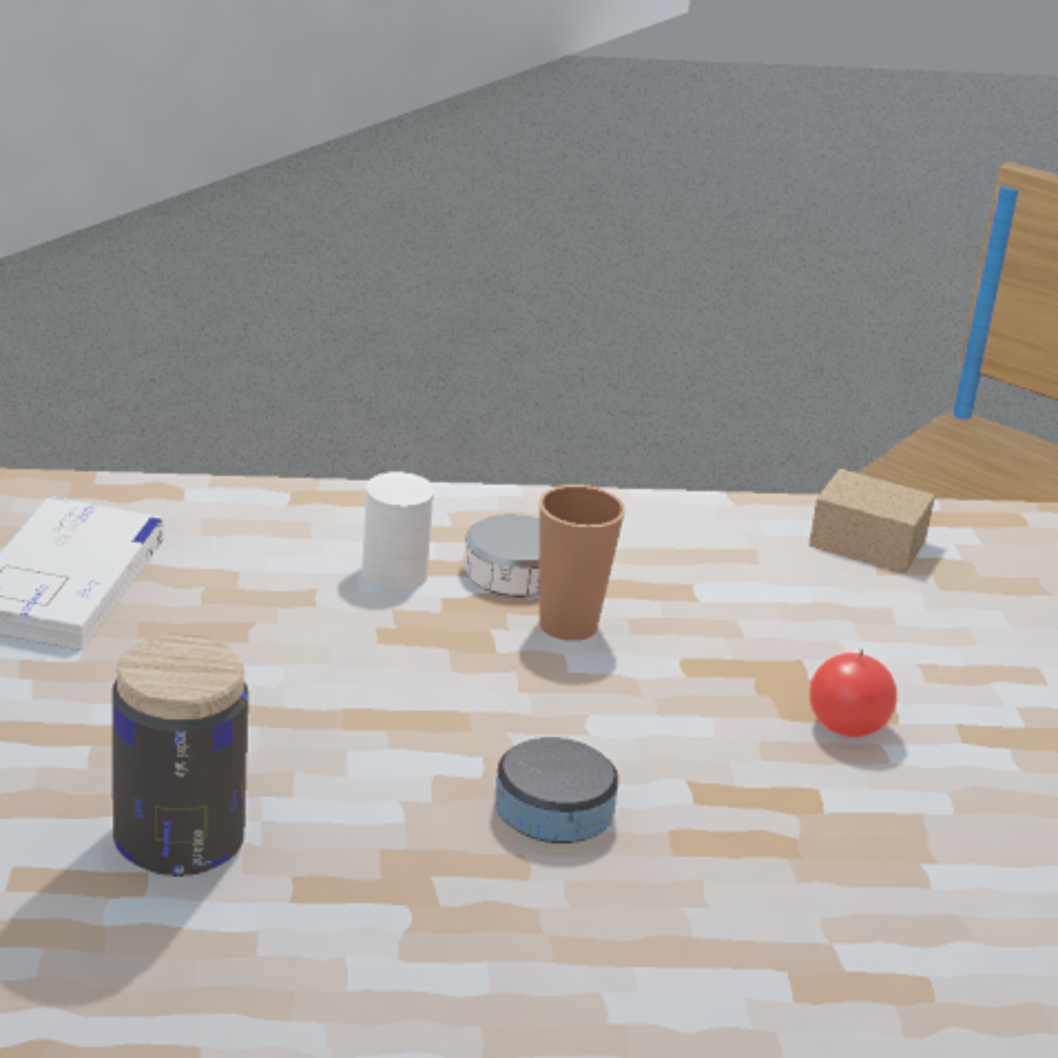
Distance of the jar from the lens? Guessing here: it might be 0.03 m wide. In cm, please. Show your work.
Physical span ≈ 8.6 cm
Edges: (113, 754), (246, 754)
Span in the image = 246 − 113 = 133 px
Focal length ≈ 2160 px
Distance from the camera = focal length × physical span ÷ span in the image = 2160 × 8.6 ÷ 133 = 139.7 cm
